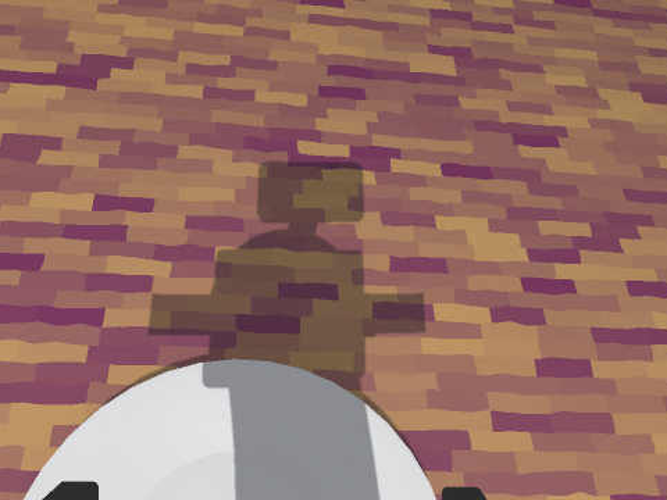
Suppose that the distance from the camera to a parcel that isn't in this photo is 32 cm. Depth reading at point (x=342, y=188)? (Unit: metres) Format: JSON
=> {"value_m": 0.469}
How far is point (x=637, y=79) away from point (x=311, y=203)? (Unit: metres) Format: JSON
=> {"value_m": 0.346}
